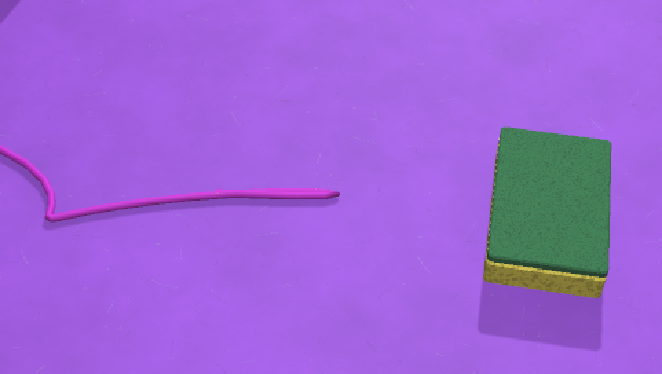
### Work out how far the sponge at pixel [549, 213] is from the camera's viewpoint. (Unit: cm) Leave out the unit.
71.7

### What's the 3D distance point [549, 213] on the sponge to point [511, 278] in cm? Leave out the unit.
4.5

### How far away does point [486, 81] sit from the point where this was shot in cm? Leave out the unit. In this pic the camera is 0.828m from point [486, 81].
82.8

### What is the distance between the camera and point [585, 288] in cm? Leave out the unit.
70.3

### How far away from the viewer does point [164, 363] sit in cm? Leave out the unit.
67.6

